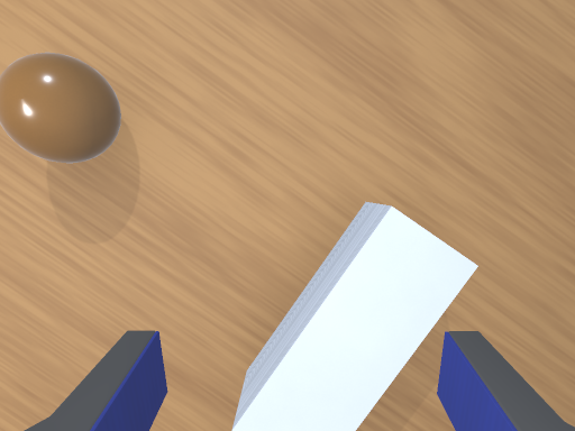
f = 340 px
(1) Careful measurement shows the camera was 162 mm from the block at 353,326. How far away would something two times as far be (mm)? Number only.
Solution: 324
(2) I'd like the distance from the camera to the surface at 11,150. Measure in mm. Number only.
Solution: 214
